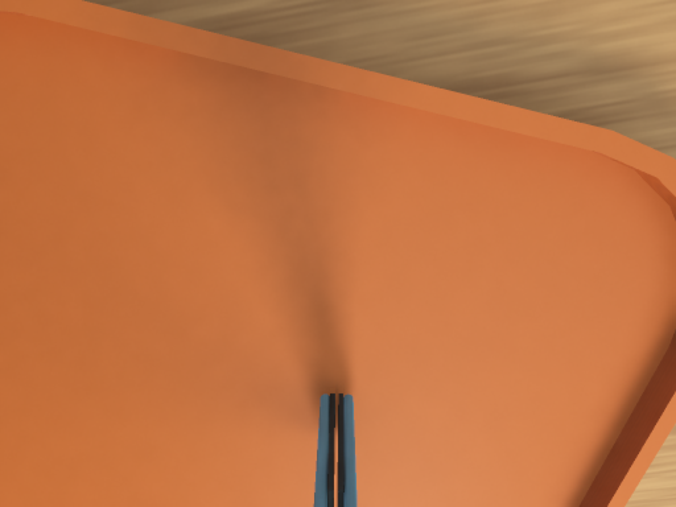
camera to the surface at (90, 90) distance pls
Approx. 124mm
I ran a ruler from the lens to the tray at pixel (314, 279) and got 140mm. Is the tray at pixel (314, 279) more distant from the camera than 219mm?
No
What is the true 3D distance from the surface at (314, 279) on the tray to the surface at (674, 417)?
Approx. 118mm
